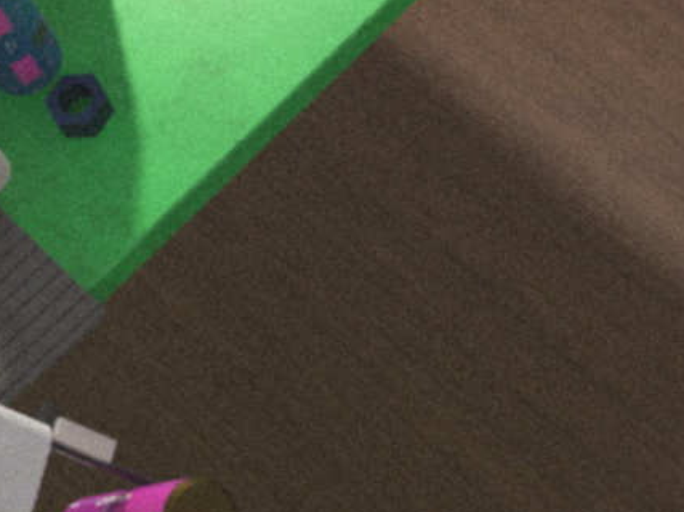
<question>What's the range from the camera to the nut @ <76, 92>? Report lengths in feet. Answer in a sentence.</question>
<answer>The range from the camera to the nut @ <76, 92> is 7.9 feet.</answer>
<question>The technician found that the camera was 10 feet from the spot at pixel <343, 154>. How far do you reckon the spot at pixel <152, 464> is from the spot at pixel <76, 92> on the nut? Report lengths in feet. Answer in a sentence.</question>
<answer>The vector from the spot at pixel <76, 92> on the nut to the spot at pixel <152, 464> has a length of 2.6 feet.</answer>
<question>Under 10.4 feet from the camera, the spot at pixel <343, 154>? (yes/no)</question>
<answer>yes</answer>
